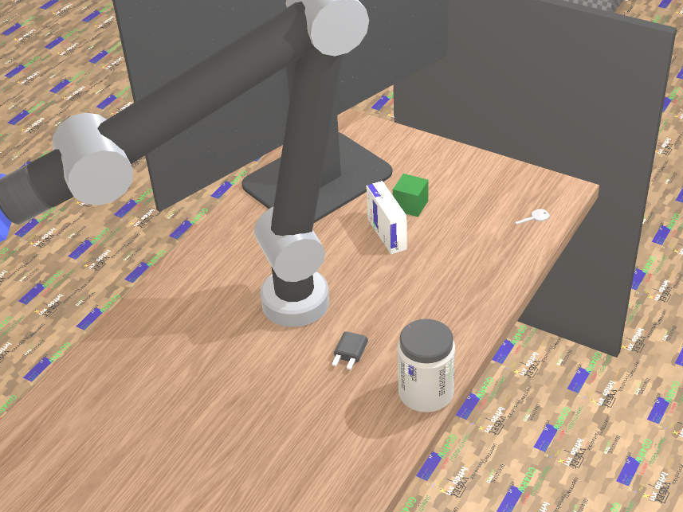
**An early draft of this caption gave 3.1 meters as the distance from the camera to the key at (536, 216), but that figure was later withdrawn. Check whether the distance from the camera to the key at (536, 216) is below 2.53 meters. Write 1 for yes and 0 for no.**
1

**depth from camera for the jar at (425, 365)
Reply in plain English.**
Around 1.47 meters.

